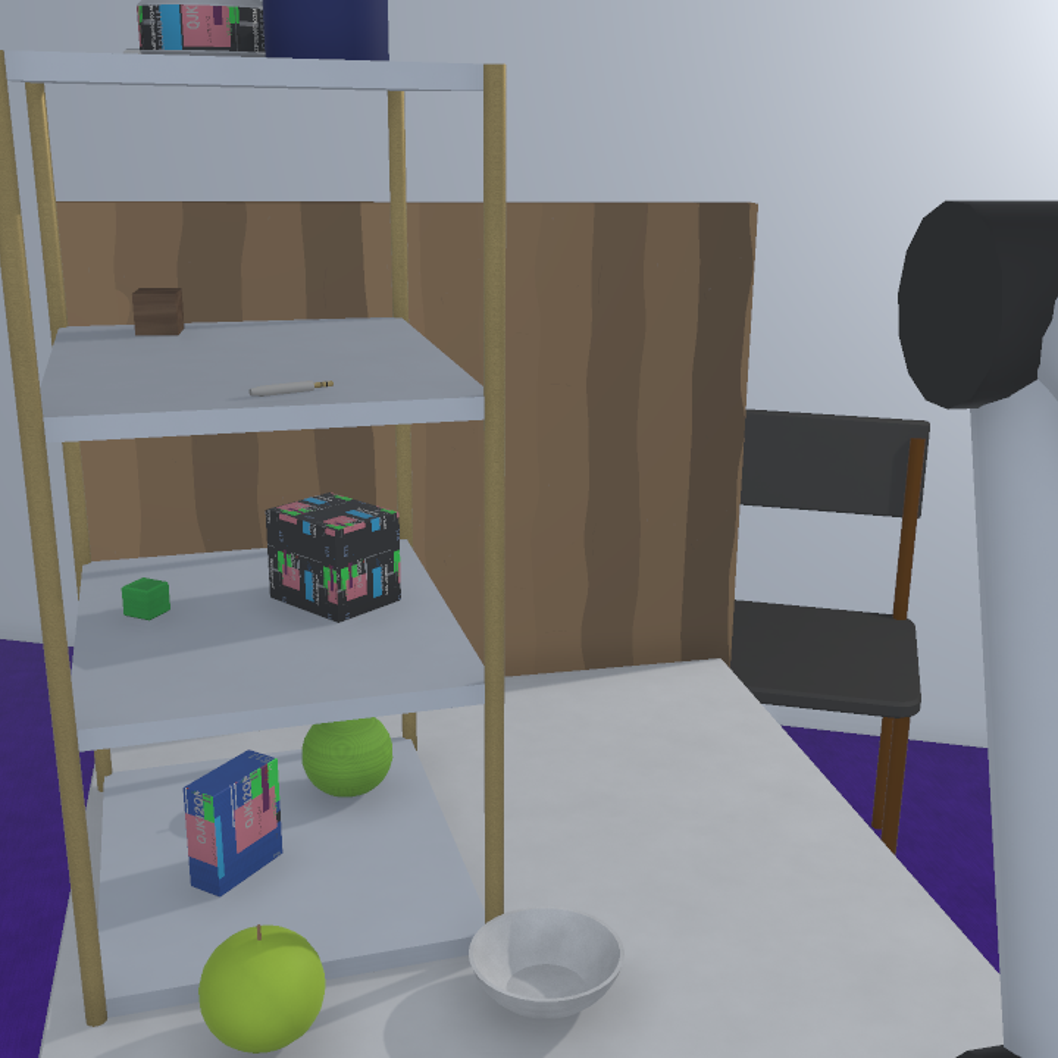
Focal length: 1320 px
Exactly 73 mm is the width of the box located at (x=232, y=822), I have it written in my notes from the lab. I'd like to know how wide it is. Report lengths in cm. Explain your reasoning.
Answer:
Physical size = 7.3 cm (given)
Answer: 7.3 cm
